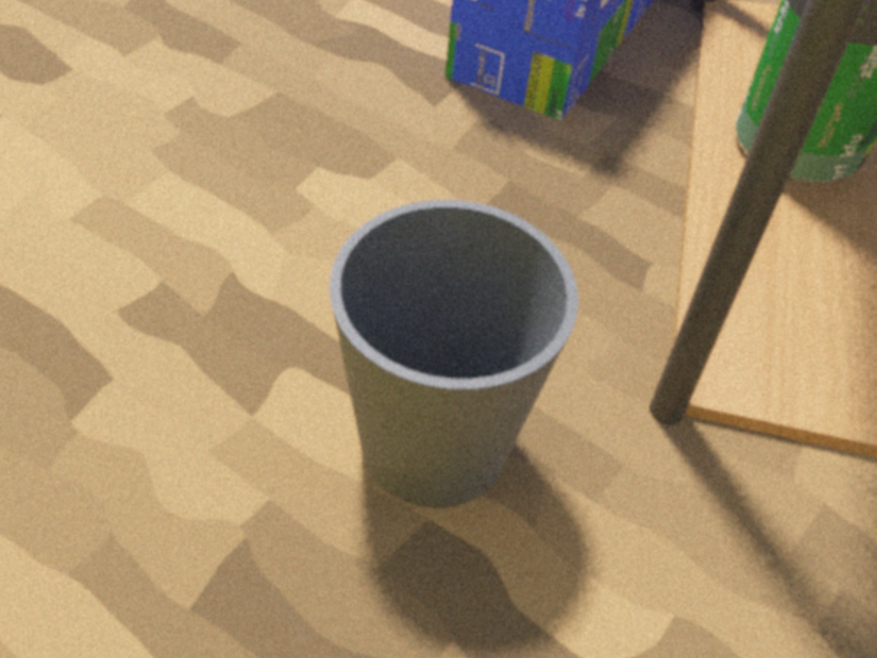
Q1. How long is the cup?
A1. 0.093 m

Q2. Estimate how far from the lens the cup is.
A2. 0.356 m

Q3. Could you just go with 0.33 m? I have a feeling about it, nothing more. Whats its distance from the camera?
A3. 0.356 m

